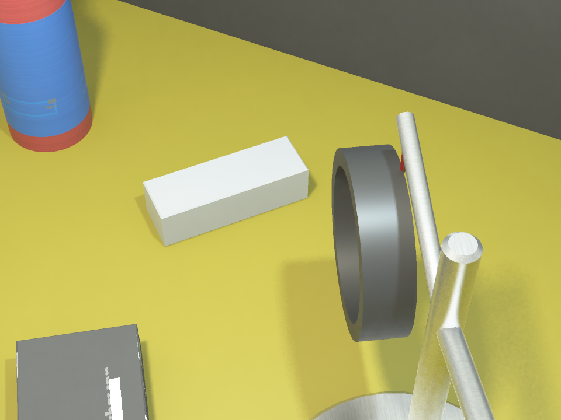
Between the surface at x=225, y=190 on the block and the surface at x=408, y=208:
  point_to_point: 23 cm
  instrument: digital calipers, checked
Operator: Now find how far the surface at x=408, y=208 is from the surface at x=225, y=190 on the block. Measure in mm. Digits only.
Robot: 230
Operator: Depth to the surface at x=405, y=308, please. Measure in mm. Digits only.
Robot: 491
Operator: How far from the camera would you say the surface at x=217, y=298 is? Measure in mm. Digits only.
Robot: 672
